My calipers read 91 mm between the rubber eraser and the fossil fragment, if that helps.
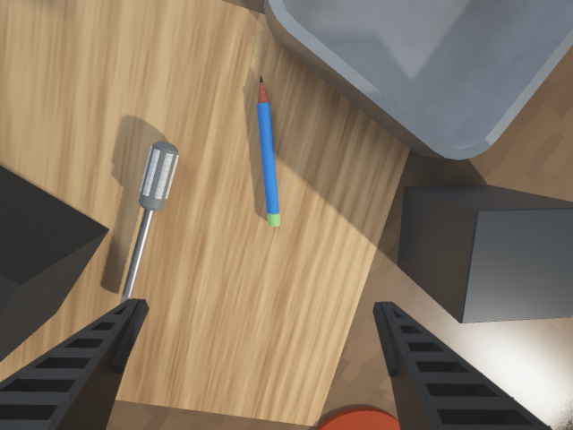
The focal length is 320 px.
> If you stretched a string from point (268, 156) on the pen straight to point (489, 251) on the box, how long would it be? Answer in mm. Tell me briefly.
Approximately 138 mm.
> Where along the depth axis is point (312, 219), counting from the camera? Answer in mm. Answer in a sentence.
It's roughly 234 mm from the lens.
